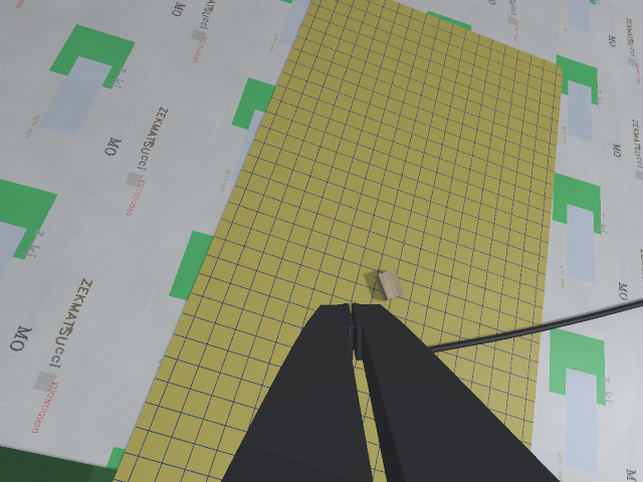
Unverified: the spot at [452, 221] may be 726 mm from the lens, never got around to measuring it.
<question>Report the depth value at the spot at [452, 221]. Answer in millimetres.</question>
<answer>440 mm</answer>
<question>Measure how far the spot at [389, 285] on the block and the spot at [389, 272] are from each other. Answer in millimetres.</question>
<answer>14 mm</answer>
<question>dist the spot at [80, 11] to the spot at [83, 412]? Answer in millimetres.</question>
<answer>428 mm</answer>
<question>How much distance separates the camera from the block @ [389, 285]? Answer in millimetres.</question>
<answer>390 mm</answer>
